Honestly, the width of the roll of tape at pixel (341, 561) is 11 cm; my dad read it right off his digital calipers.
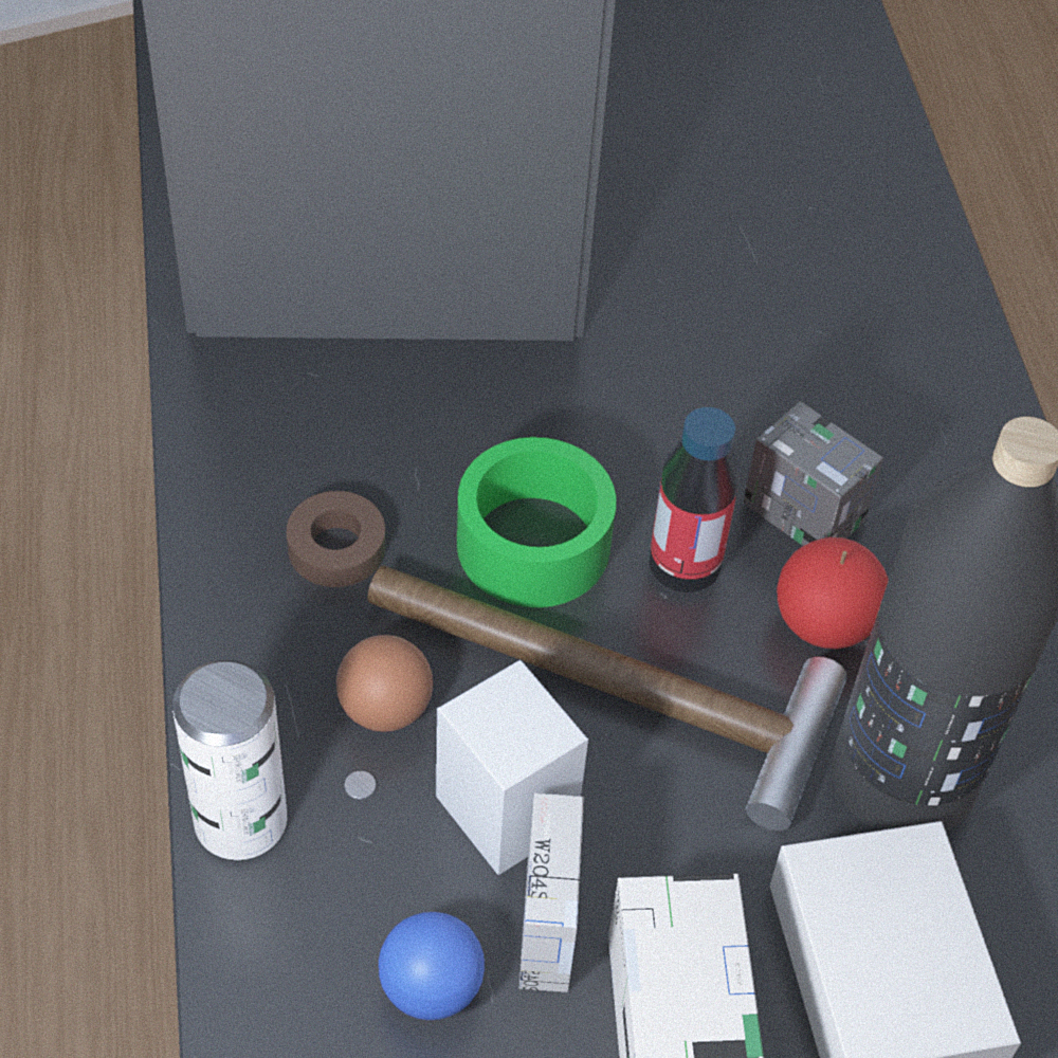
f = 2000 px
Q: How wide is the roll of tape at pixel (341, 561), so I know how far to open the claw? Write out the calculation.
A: Physical span = 11.0 cm (your figure)
Answer: 11.0 cm
